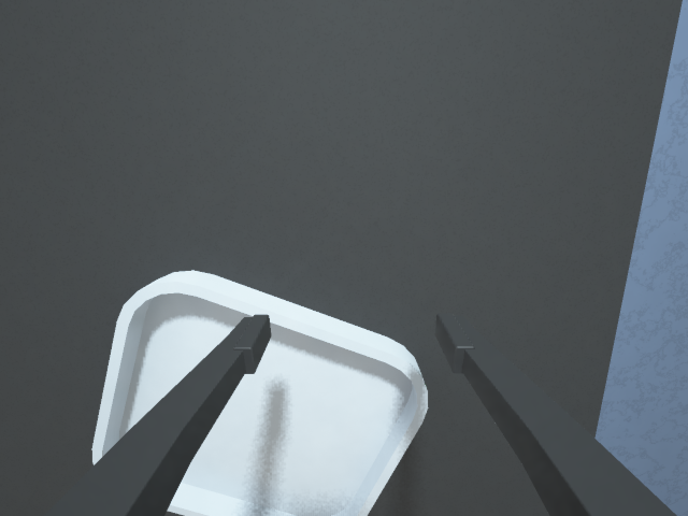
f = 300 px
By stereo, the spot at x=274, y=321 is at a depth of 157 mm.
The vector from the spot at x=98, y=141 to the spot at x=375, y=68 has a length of 140 mm.
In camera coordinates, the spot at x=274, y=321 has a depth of 157 mm.
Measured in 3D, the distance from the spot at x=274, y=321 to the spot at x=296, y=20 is 142 mm.
